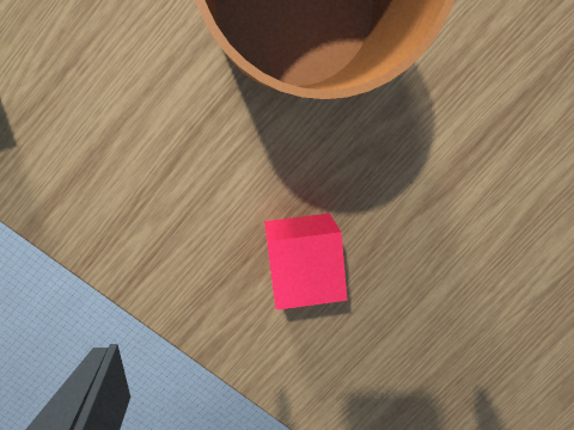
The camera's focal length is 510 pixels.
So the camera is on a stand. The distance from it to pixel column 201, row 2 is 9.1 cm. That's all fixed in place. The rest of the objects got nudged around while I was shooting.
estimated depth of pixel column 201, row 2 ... 9.1 cm
